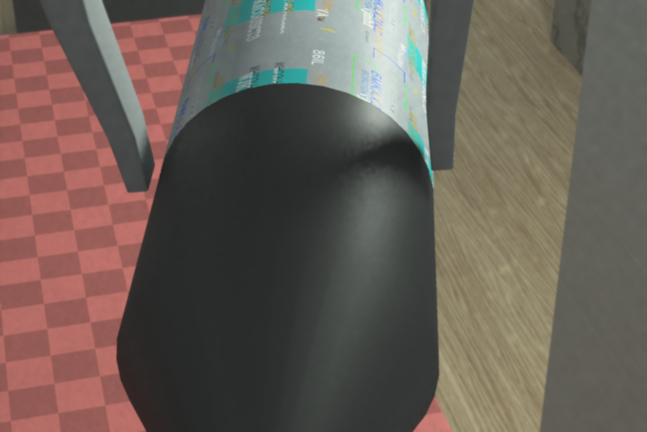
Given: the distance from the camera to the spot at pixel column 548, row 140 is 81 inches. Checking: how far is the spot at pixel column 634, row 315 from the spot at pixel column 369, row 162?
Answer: 30 inches
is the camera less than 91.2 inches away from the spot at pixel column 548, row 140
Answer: Yes
